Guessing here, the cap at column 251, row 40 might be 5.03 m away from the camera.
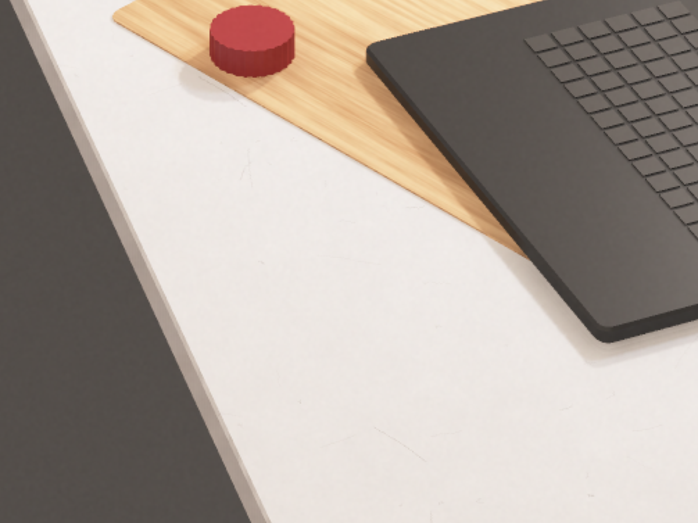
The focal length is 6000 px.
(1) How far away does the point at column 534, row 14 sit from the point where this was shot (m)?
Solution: Estimated at 3.85 m.
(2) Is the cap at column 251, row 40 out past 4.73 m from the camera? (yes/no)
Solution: No
